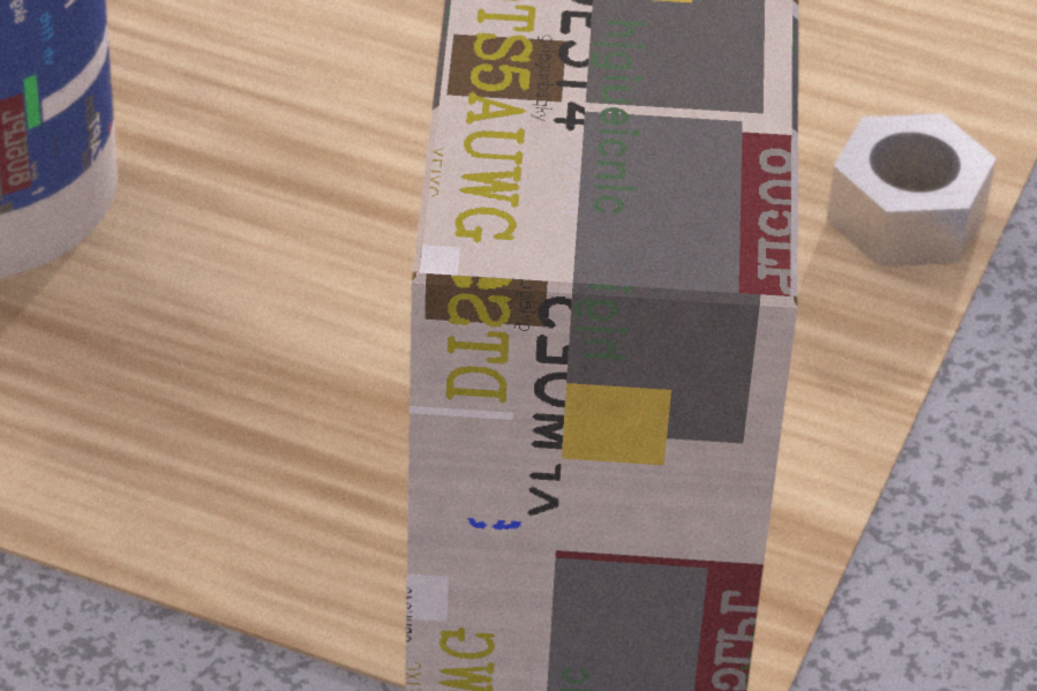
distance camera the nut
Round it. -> 62 centimetres
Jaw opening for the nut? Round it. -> 3 centimetres
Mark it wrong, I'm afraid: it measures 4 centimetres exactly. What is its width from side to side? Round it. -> 4 centimetres
